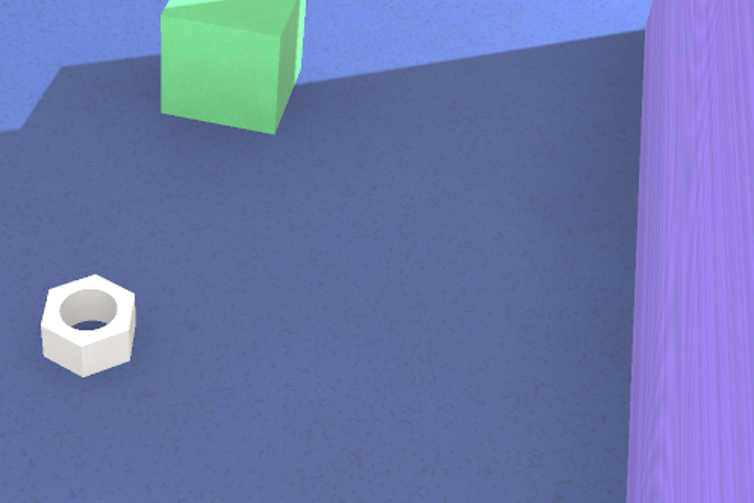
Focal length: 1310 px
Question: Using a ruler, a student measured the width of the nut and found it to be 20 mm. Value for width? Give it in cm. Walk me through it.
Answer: Physical span = 2.0 cm (as stated)
So the width is 2.0 cm.
